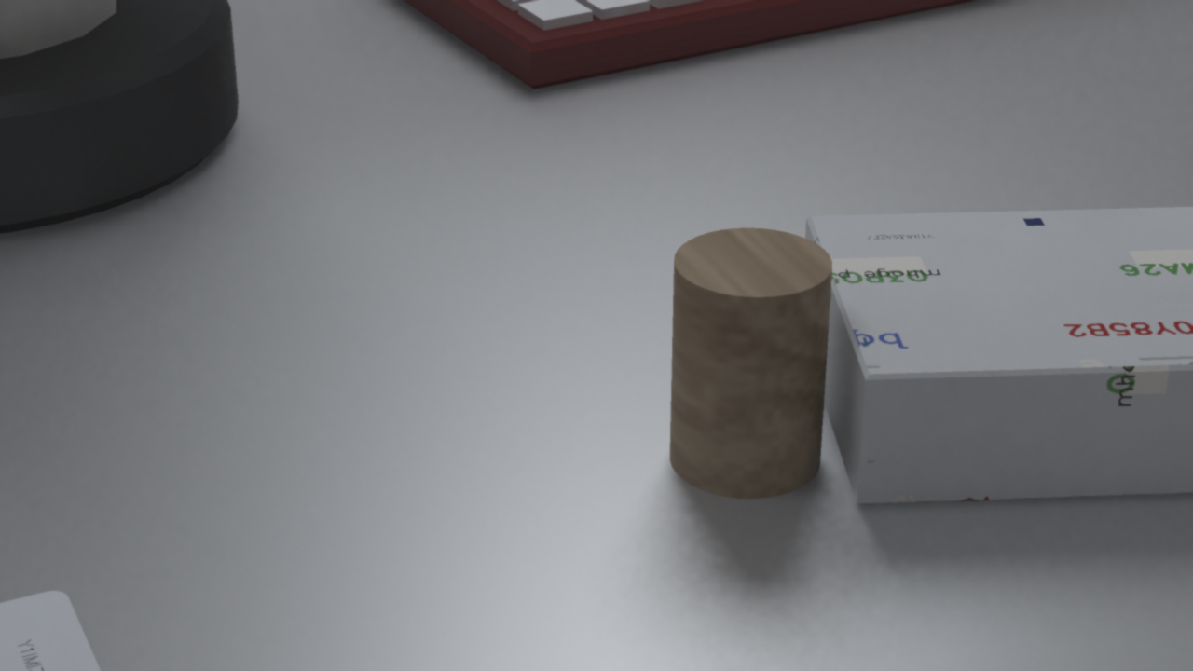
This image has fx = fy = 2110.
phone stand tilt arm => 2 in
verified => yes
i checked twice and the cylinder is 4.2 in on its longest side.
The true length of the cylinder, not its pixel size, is 4.2 in.
